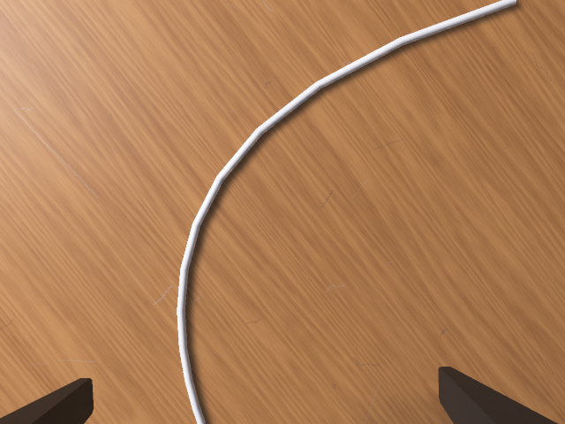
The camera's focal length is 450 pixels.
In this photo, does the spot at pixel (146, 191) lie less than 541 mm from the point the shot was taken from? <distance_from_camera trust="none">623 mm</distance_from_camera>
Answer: Yes.
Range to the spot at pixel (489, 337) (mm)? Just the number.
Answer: 234
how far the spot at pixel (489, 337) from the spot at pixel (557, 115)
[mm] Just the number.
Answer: 120
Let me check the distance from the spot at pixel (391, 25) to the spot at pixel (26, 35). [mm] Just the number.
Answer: 184
